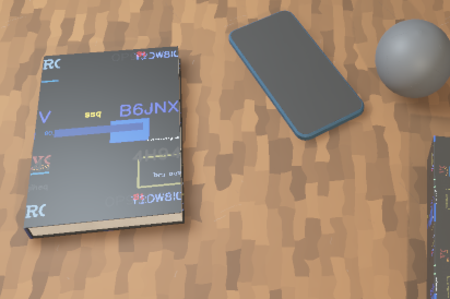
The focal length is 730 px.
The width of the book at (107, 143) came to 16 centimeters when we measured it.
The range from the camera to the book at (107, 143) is 80 centimeters.
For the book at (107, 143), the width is 16 centimeters.
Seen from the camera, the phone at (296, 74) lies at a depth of 89 centimeters.
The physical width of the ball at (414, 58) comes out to 9 centimeters.
